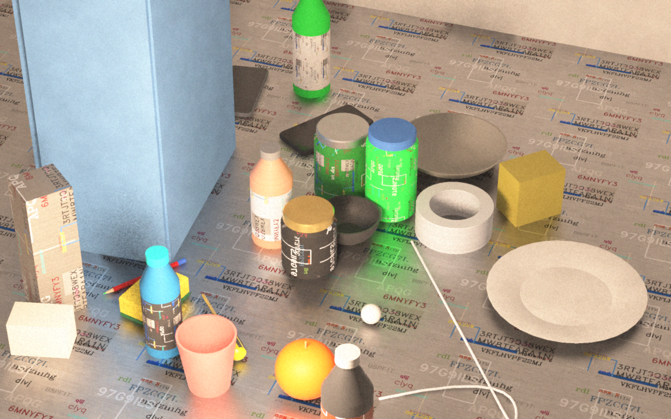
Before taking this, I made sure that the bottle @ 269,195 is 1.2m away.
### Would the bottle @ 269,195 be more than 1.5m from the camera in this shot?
no

